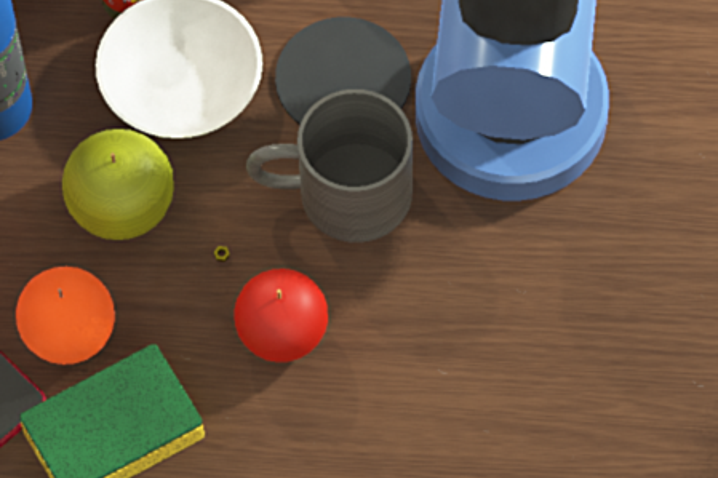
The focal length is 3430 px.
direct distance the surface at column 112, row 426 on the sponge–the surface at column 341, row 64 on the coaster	33 centimeters
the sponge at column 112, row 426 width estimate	7 centimeters
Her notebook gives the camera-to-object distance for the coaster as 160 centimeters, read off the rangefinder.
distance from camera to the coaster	160 centimeters
